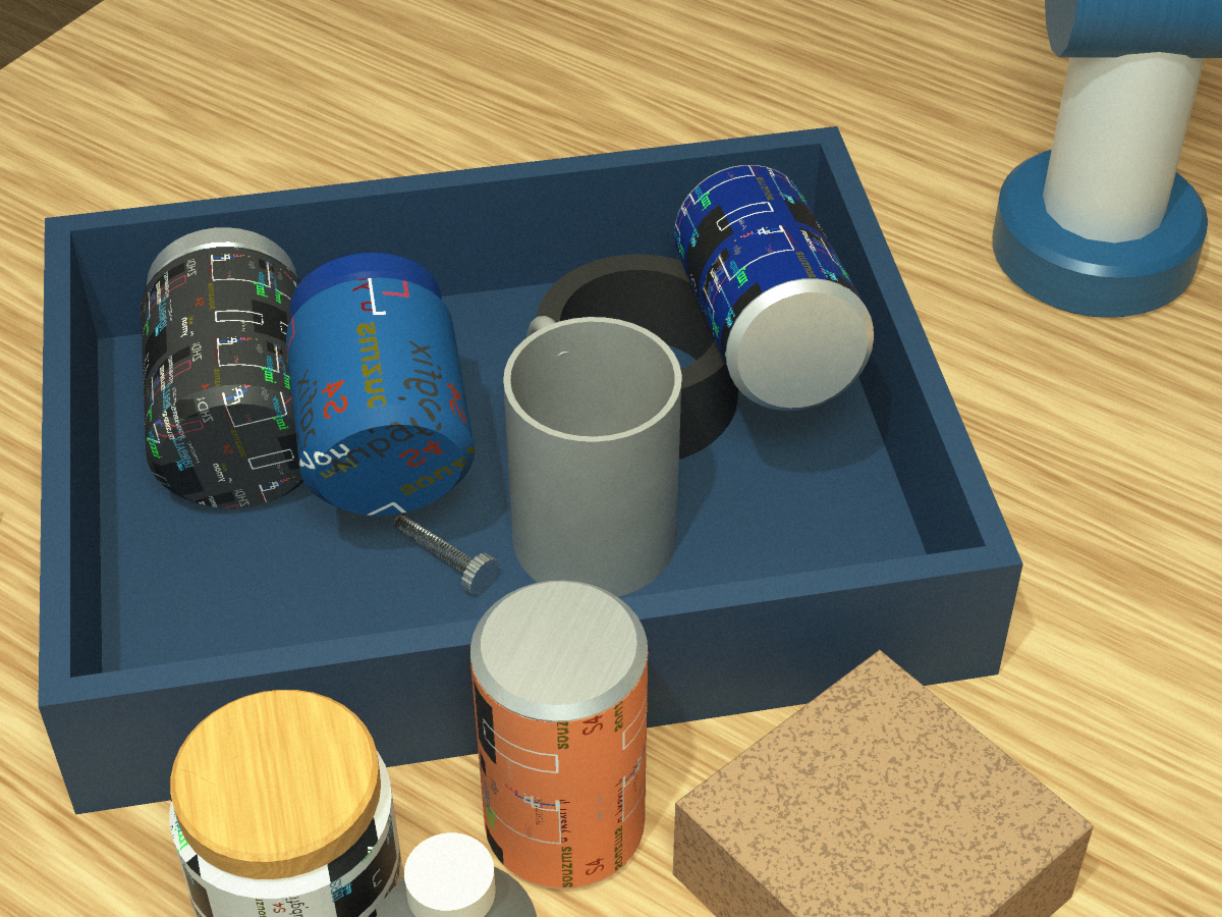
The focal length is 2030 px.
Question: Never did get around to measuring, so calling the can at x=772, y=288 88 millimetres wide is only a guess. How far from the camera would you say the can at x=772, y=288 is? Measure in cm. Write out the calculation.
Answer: Real size ≈ 6.4 cm
Endpoints: (706, 319), (836, 254)
Apparent size = √((836 − 706)² + (319 − 254)²) = 145 px
Distance = focal length × real size / apparent size = 2030 × 6.4 / 145 = 89.6 cm
